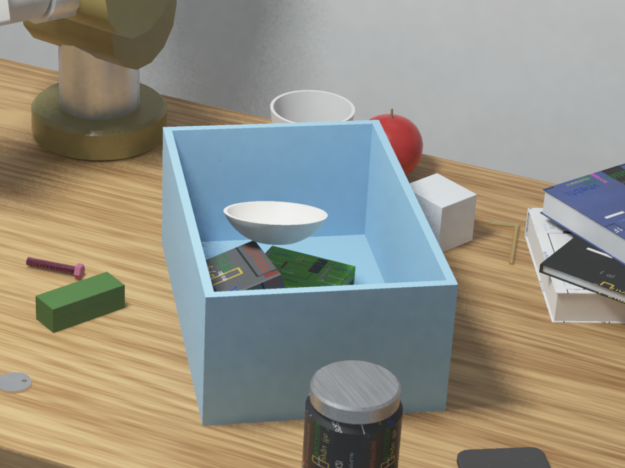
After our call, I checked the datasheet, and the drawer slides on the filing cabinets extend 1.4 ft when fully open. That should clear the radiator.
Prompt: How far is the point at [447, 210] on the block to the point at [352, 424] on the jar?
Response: Around 1.4 ft.

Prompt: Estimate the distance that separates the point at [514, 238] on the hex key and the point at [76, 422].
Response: Around 1.6 ft.

